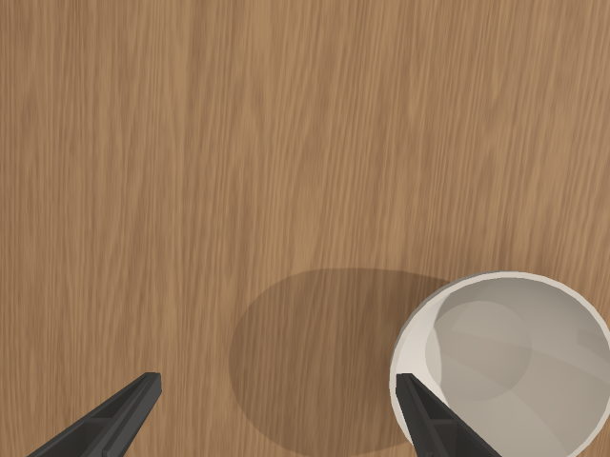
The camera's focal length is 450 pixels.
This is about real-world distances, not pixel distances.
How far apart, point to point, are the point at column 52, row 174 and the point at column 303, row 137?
About 15 cm
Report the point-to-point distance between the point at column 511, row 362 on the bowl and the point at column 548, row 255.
About 7 cm
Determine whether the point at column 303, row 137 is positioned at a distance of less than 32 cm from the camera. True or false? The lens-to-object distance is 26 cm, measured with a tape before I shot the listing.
True
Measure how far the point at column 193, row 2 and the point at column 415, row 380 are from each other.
About 23 cm
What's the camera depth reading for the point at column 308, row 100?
About 26 cm
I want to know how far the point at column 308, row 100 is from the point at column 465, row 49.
About 9 cm
